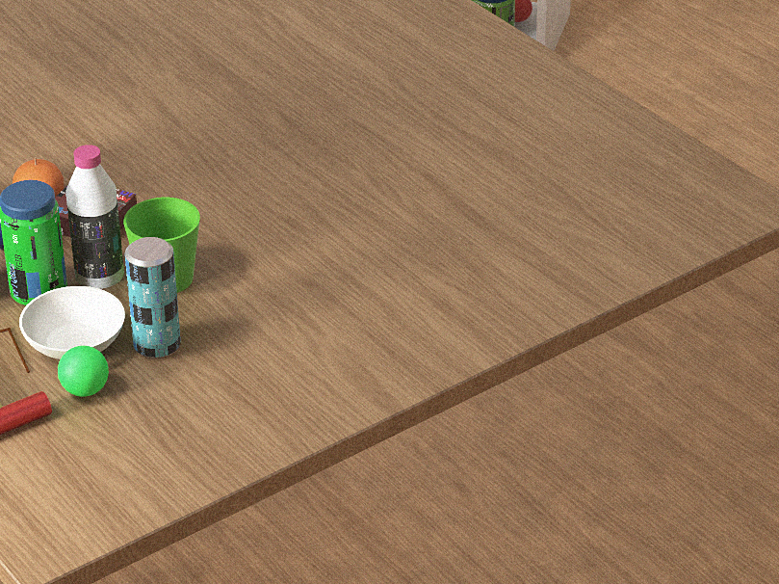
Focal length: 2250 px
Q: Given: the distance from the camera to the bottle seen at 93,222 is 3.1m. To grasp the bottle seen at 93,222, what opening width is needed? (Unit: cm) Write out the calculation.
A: Distance = 310.0 cm (your figure)
Edge pixels: (68, 219), (118, 214)
Size in the image = √((118 - 68)² + (219 - 214)²) = 50 px
Physical size = distance · size in the image / focal length = 310.0 · 50 / 2250 = 6.9 cm
